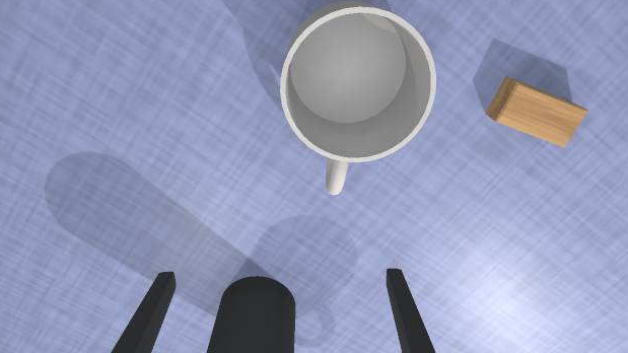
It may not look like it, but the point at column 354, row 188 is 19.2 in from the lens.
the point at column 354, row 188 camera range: 19.2 in.
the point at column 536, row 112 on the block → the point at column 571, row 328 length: 12.7 in.
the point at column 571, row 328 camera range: 22.5 in.
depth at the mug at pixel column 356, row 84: 17.2 in.
